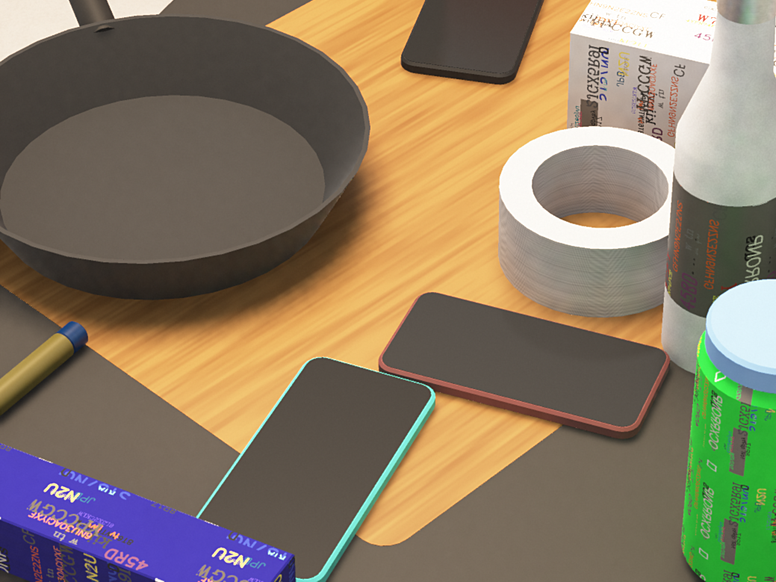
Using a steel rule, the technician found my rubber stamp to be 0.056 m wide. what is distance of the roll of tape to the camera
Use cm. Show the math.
Real size: about 9.3 cm
Edge pixels: (499, 214), (668, 227)
Size in pixels = sqrt((668 - 499)^2 + (227 - 214)^2) = 169 px
Focal length: about 2490 px
Depth = focal length * real size / size in pixels = 2490 * 9.3 / 169 = 137.0 cm
